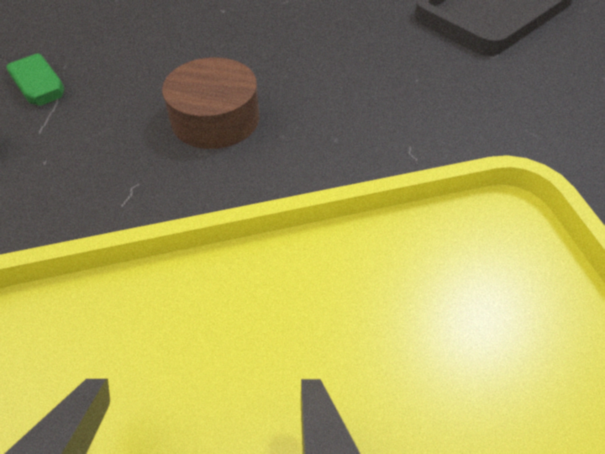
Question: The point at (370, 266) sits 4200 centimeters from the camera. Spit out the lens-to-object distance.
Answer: That 4200 centimeters doesn't fit this picture. I'd estimate 21.5 centimeters.

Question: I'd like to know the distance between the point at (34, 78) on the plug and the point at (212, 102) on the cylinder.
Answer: 10.9 centimeters

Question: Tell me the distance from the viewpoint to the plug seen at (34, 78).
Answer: 28.4 centimeters

